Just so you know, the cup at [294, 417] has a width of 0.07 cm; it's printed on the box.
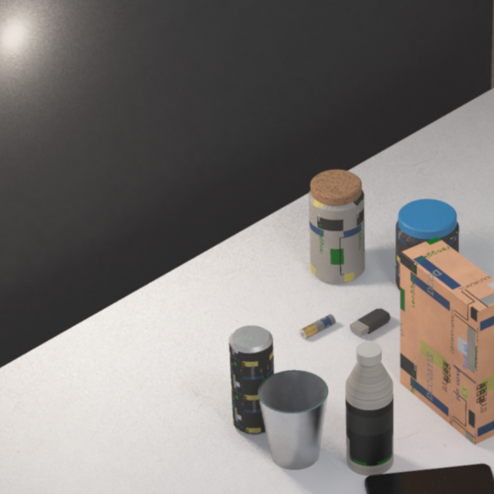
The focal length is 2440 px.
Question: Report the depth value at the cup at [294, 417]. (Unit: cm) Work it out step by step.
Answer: 0.07 cm can't be right, so I'll go by the picture.
Actual size ≈ 7.2 cm
Opposite edges: (263, 420), (324, 420)
Size in the image = 324 - 263 = 61 px
Depth = focal length * actual size / size in the image = 2440 * 7.2 / 61 = 288.0 cm
